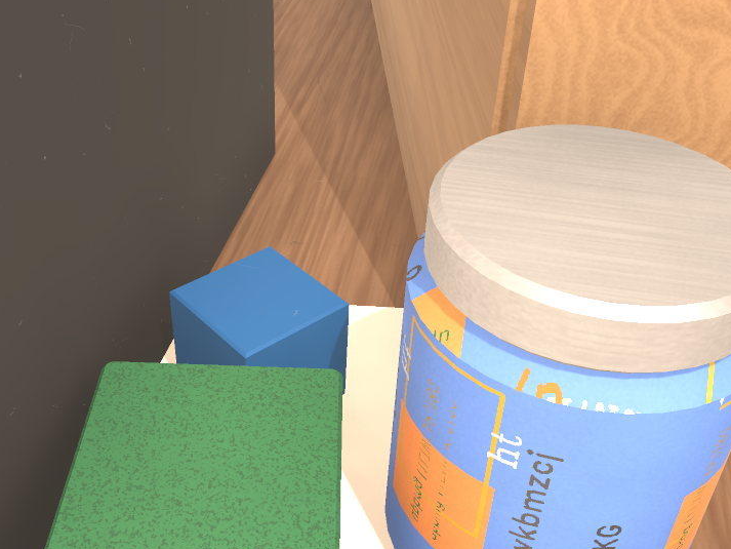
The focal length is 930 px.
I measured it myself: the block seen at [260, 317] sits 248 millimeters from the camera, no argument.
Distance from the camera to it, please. 248 millimeters
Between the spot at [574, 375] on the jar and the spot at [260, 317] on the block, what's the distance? about 105 millimeters
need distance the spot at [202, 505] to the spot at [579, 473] about 78 millimeters
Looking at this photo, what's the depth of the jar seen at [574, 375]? about 165 millimeters
